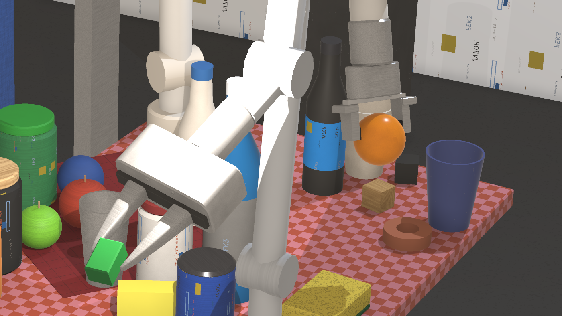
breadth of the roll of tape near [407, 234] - 7cm
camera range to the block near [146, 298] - 270cm
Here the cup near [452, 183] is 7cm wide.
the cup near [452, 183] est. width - 7cm
